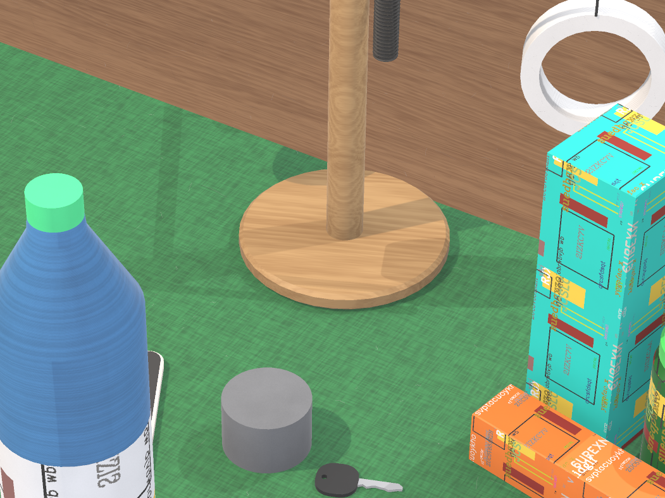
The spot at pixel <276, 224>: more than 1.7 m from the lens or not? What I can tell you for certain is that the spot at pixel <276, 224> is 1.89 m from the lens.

Yes.

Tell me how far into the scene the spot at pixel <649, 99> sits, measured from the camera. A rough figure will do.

That's 1.77 m.

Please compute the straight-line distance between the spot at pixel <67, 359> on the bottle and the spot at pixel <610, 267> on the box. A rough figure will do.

0.42 m

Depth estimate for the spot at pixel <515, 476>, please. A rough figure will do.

1.66 m from the camera.

